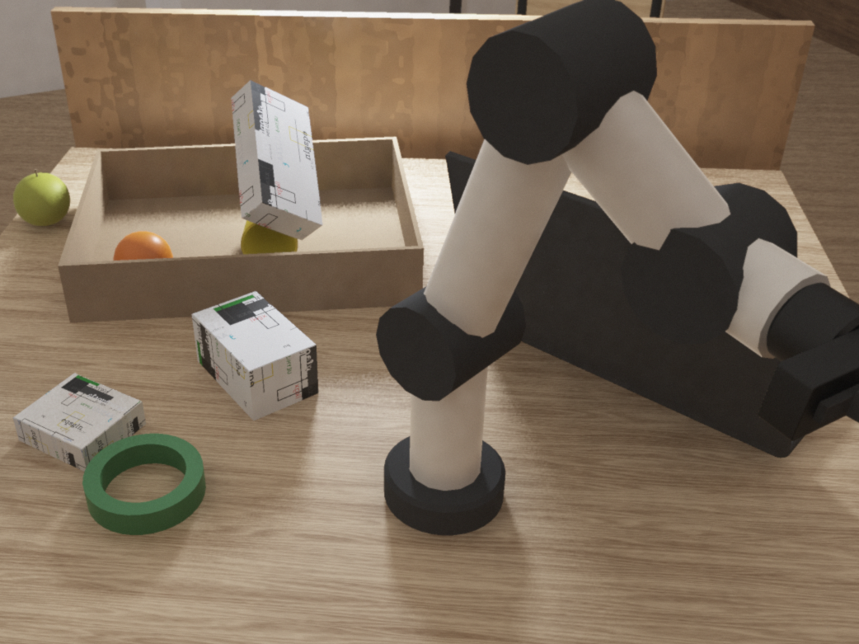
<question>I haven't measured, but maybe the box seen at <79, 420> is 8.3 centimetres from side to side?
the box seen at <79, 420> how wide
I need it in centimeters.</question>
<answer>9.1</answer>
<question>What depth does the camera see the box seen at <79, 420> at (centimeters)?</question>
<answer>94.9</answer>
